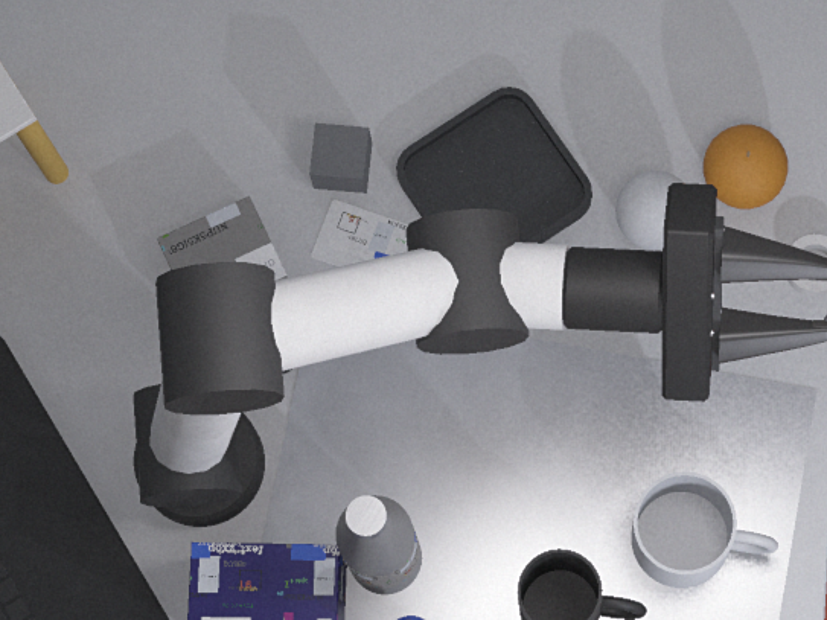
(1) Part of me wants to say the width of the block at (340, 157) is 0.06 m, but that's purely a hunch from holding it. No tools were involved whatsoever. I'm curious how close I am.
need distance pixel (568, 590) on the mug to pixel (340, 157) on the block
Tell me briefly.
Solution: Approximately 0.41 m.
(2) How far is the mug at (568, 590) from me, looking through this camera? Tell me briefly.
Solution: 2.27 m.
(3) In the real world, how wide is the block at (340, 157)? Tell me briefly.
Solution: I'd say 0.05 m.
